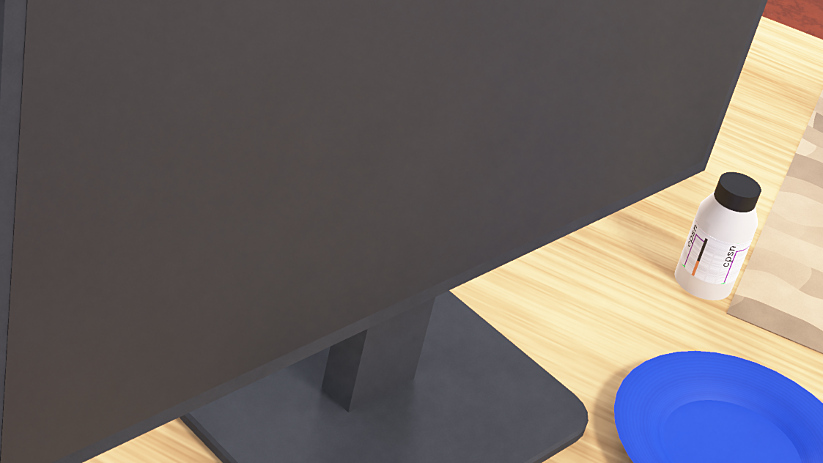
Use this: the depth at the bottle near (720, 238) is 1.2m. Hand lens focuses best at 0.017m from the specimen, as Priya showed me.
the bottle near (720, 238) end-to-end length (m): 0.107
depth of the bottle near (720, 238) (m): 1.2
